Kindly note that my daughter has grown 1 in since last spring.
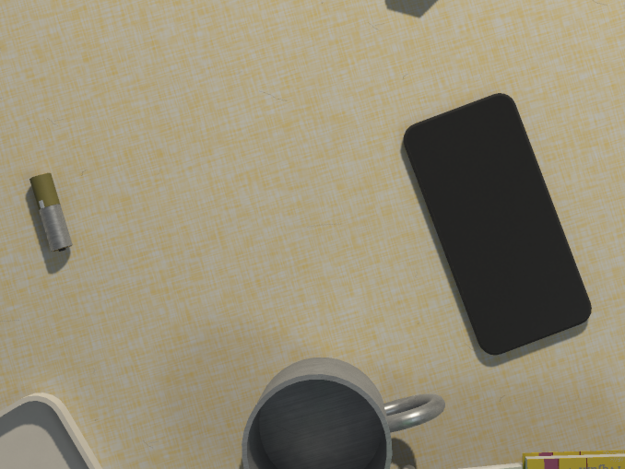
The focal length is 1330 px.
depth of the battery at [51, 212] Approximately 34 in.
